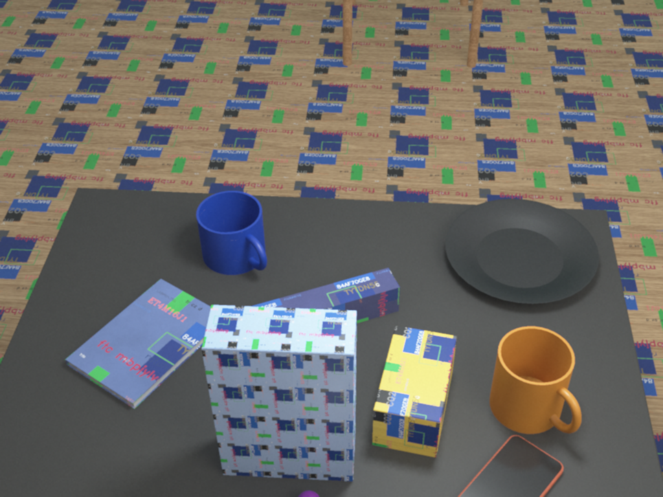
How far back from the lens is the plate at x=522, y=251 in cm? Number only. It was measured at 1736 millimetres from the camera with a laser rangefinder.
173.6
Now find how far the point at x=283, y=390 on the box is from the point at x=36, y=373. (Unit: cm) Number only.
53.3
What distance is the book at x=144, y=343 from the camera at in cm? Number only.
156.6
